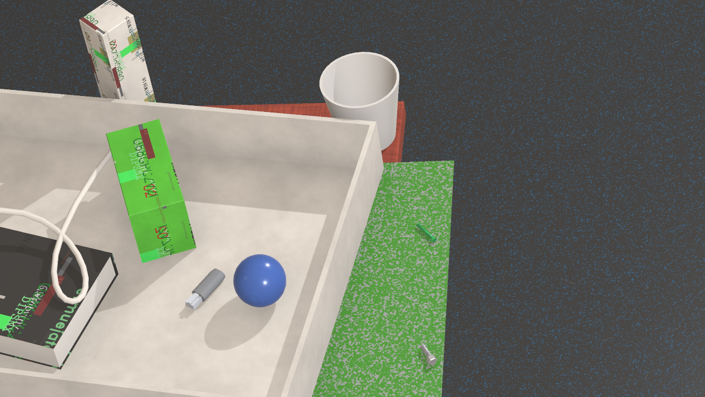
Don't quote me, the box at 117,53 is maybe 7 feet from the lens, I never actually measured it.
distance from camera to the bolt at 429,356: 8 feet
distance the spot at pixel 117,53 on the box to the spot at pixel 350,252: 1 foot
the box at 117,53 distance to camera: 8 feet
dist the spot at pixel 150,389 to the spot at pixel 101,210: 1 foot
